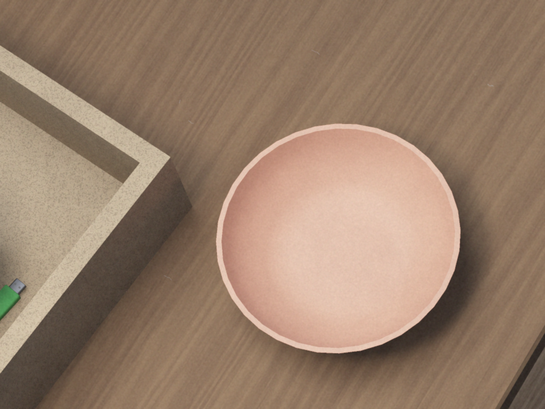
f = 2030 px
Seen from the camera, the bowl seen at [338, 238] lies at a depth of 117 centimetres.
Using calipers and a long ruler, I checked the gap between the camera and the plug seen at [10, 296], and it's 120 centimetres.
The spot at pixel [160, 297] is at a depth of 120 centimetres.
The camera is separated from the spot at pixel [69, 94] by 117 centimetres.
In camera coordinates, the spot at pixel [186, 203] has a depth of 120 centimetres.
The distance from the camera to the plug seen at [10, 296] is 120 centimetres.
